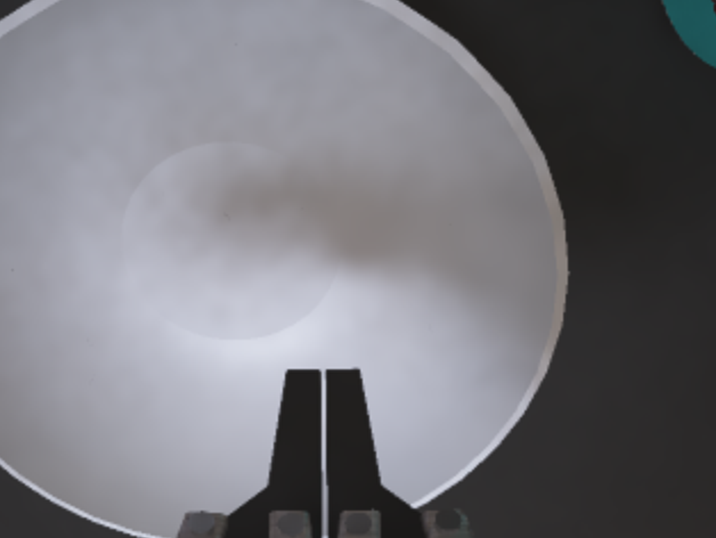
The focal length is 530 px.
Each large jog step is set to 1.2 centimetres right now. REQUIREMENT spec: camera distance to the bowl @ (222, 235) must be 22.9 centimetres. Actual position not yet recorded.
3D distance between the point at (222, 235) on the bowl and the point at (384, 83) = 7.6 centimetres
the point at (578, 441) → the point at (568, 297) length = 9.4 centimetres
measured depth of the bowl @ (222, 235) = 17 centimetres
